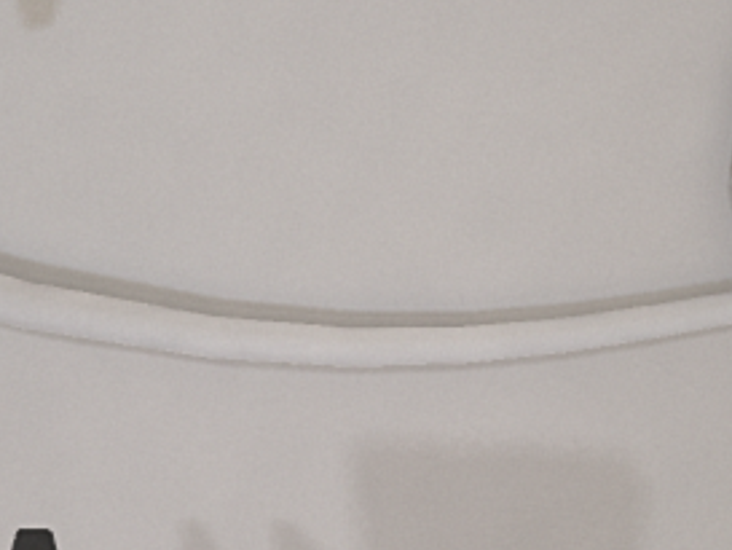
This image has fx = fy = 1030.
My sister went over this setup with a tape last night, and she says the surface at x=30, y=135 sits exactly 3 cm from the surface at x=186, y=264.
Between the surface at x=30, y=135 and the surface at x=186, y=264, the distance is 3 cm.
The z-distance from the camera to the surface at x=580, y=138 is 15 cm.
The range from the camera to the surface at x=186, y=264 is 14 cm.
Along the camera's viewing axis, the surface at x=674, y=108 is 16 cm out.
